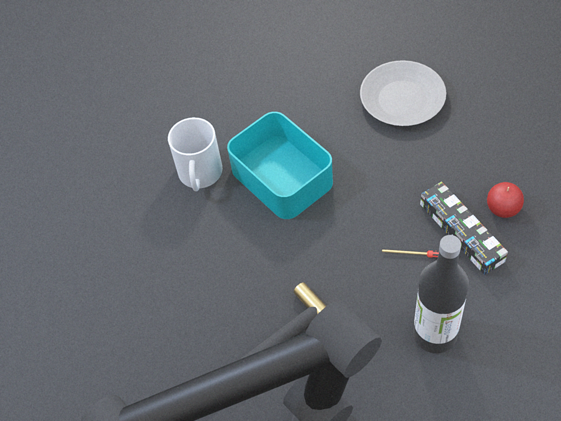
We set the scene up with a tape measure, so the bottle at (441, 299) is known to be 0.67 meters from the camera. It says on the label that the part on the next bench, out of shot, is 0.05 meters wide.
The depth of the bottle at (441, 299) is 0.67 meters.
